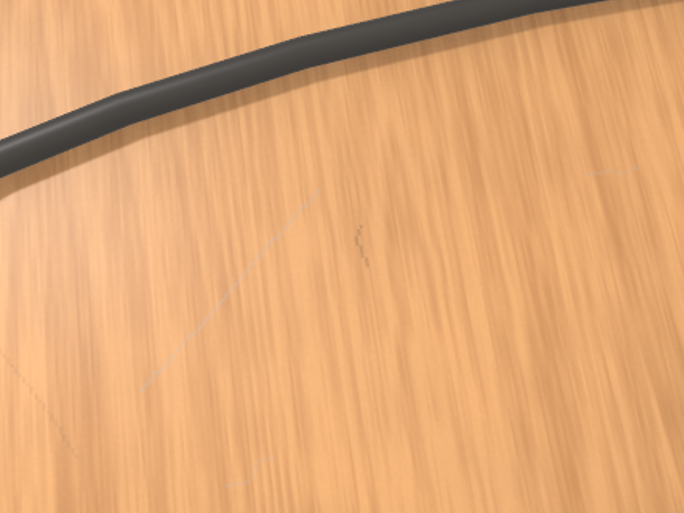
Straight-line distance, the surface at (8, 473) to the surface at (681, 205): 0.13 metres.
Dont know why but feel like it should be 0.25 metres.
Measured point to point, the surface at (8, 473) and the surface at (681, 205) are 0.13 metres apart.
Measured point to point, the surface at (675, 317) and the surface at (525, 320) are 0.03 metres apart.
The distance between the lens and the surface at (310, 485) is 0.12 metres.
